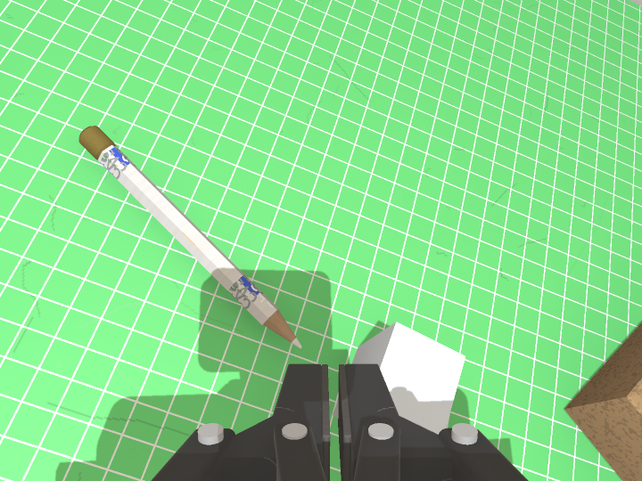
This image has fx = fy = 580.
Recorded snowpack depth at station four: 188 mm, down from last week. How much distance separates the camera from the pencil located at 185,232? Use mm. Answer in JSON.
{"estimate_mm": 200}
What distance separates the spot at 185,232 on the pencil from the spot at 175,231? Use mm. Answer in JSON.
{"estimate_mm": 4}
